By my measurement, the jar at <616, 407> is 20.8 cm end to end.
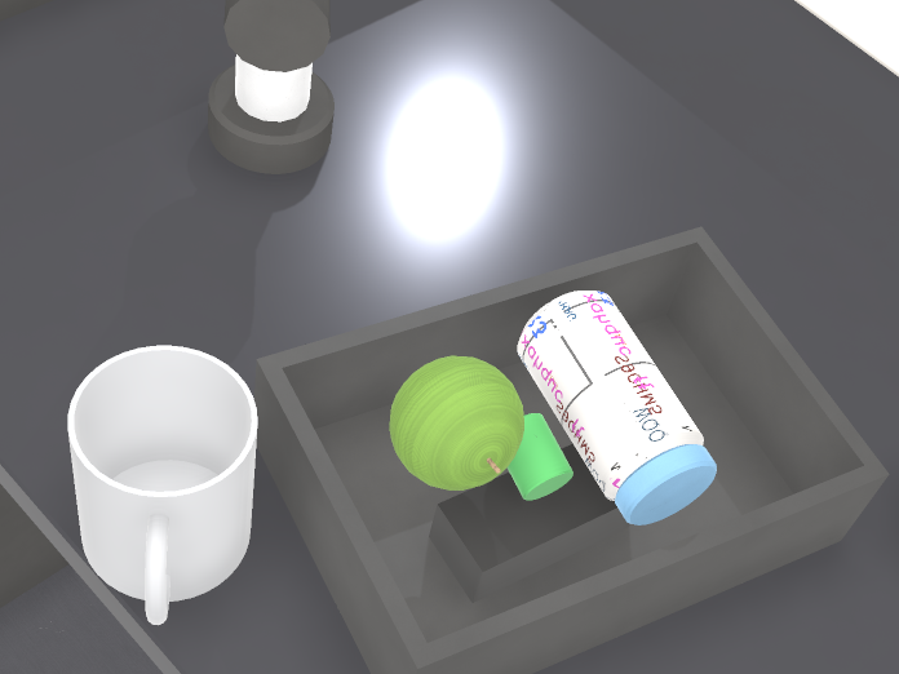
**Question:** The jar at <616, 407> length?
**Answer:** 20.8 cm.

